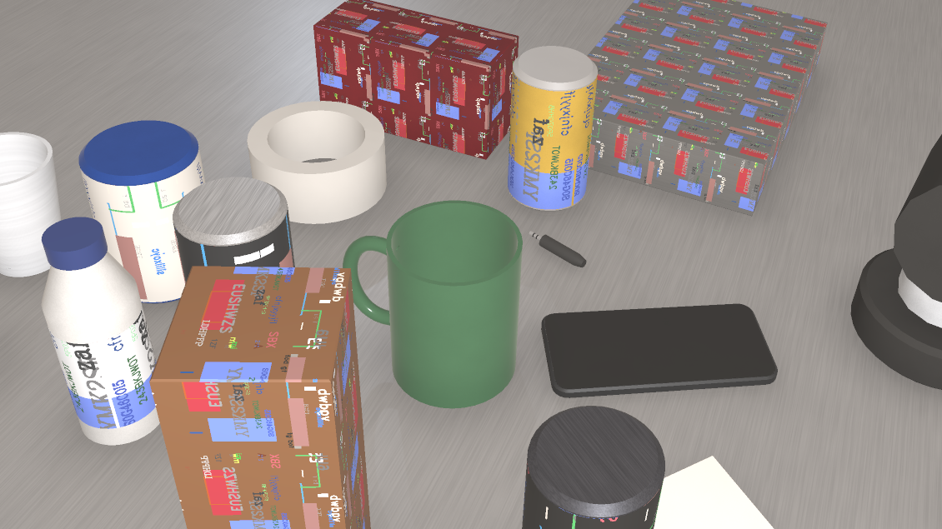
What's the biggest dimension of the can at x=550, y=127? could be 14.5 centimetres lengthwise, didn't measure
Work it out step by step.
Depth ≈ 80.0 cm
Edge pixels: (548, 211), (556, 45)
Size in pixels = sqrt((556 - 548)^2 + (211 - 45)^2) = 166 px
Focal length ≈ 1000 px
Actual size = depth * size in pixels / focal length = 80.0 * 166 / 1000 = 13.3 cm
